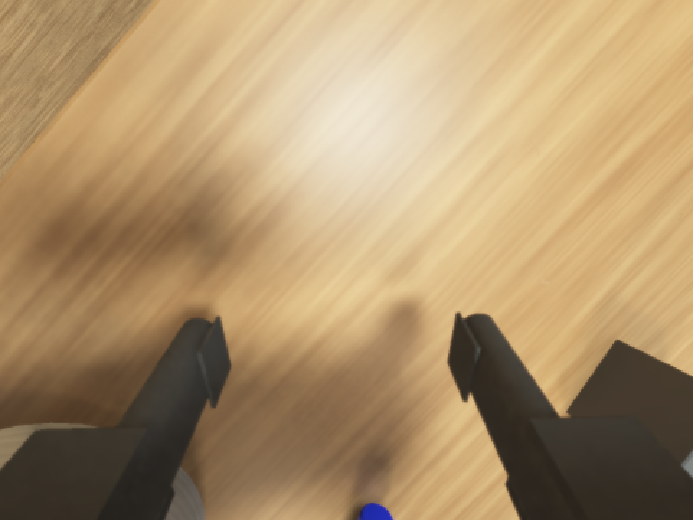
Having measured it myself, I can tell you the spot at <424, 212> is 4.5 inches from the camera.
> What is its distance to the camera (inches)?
4.5 inches
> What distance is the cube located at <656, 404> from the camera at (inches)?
5 inches
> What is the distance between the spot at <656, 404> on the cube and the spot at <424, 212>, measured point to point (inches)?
4.7 inches
